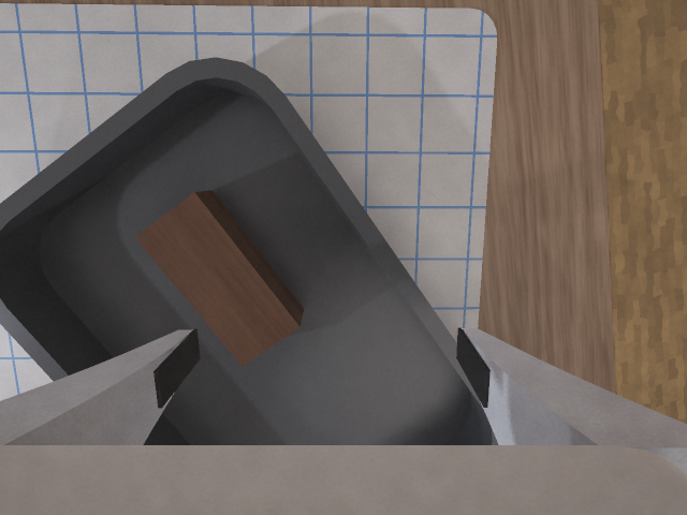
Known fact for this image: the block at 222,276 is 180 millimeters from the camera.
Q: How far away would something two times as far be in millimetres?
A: 360 millimeters.
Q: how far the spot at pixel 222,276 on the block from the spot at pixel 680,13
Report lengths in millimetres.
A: 1273 millimeters.
